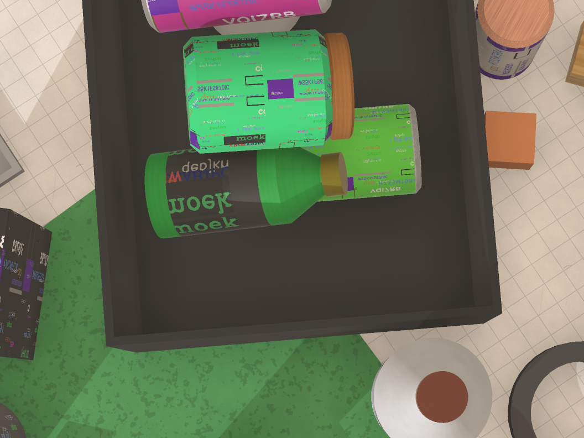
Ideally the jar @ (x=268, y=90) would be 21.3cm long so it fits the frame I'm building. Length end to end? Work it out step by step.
Distance from the camera ≈ 119.8 cm
Edges: (186, 95), (352, 84)
Size in pixels = √((352 - 186)² + (95 - 84)²) = 166 px
Focal length ≈ 1810 px
True size = distance from the camera × size in pixels / focal length = 119.8 × 166 / 1810 = 11.0 cm
